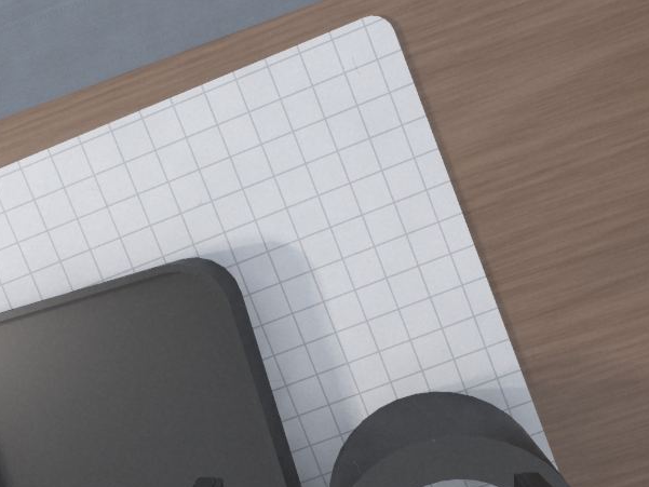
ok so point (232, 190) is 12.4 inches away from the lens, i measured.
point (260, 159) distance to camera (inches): 12.3
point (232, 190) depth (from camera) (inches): 12.4
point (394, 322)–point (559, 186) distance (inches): 5.3
